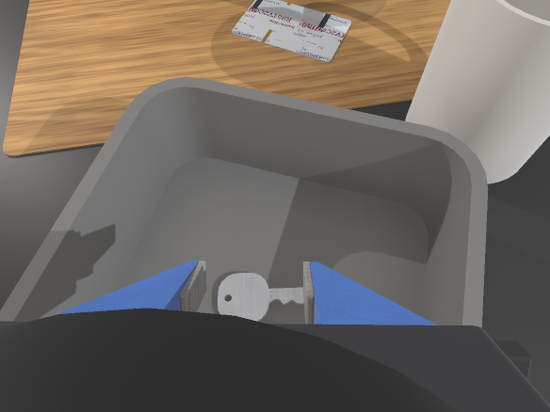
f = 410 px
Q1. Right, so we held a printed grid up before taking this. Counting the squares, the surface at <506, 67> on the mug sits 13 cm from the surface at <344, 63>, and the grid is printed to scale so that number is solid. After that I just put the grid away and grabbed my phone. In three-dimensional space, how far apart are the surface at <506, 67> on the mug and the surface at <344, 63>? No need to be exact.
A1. 13 cm

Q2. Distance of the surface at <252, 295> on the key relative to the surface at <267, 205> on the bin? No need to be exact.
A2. approx. 5 cm

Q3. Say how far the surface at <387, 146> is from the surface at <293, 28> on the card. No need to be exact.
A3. approx. 15 cm

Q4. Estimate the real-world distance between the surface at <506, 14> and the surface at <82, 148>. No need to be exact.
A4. approx. 23 cm

